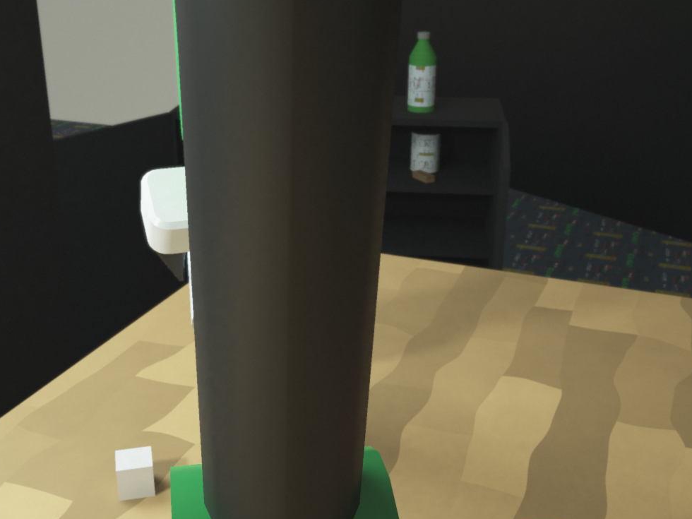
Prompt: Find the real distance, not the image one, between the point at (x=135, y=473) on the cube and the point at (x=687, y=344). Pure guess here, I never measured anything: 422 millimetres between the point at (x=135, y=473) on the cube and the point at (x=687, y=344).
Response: 567 millimetres

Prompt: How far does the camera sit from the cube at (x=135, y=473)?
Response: 643 millimetres

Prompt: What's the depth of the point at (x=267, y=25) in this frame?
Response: 245 millimetres

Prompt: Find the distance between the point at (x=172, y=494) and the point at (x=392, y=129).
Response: 2087 millimetres

